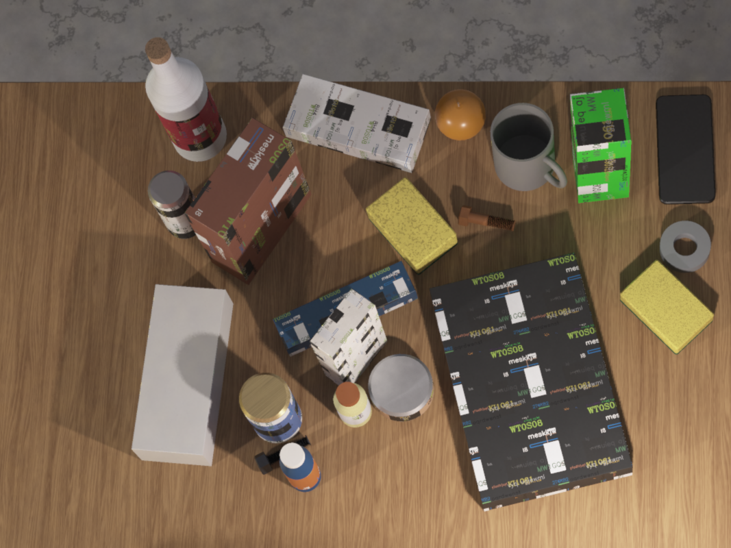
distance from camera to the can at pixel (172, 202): 276 centimeters
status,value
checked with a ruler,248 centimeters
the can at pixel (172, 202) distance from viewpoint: 248 centimeters
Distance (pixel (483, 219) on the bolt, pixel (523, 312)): 14 centimeters
